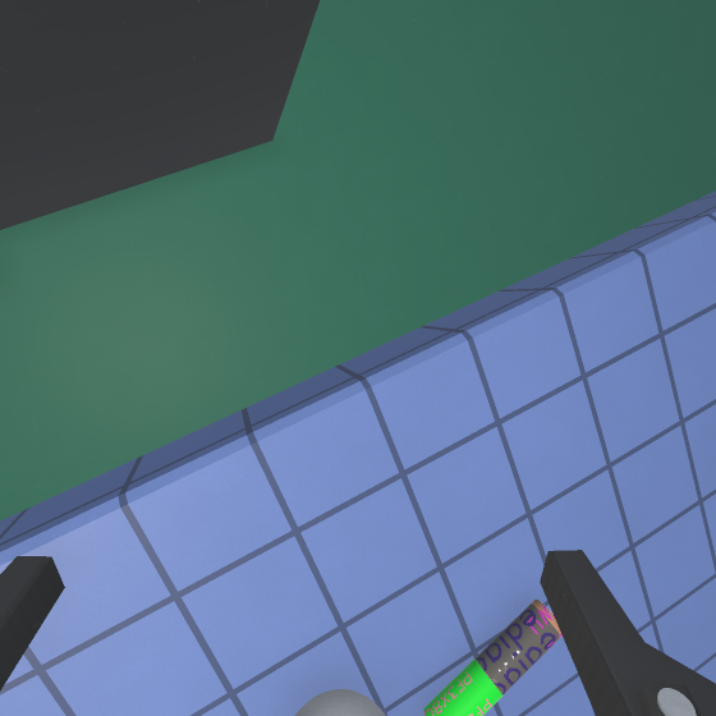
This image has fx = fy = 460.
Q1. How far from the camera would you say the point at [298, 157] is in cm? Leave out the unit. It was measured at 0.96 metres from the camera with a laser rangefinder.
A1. 96

